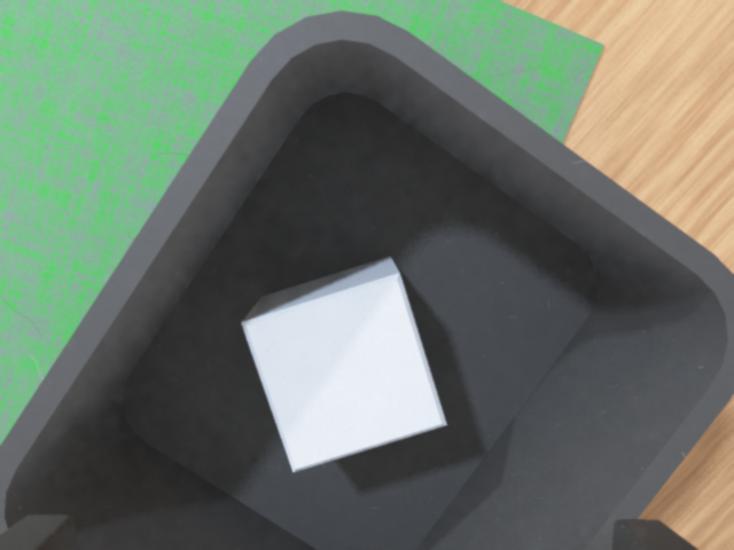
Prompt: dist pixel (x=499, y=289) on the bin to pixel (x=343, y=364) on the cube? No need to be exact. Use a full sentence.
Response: From pixel (x=499, y=289) on the bin to pixel (x=343, y=364) on the cube it is 7 centimetres.

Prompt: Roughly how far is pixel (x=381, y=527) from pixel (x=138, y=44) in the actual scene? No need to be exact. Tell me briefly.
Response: Straight-line distance, pixel (x=381, y=527) to pixel (x=138, y=44): 18 centimetres.

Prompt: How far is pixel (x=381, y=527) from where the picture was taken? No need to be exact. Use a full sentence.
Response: Pixel (x=381, y=527) is at a depth of 23 centimetres.

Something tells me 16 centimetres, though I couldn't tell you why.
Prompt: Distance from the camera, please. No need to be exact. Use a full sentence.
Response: Seen from the camera, pixel (x=381, y=527) lies at a depth of 23 centimetres.

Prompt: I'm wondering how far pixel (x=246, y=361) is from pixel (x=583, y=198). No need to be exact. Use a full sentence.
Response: Going straight from pixel (x=583, y=198) to pixel (x=246, y=361) covers 12 centimetres.

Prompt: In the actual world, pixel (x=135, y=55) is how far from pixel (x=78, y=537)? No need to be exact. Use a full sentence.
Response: The straight-line distance between pixel (x=135, y=55) and pixel (x=78, y=537) is 14 centimetres.

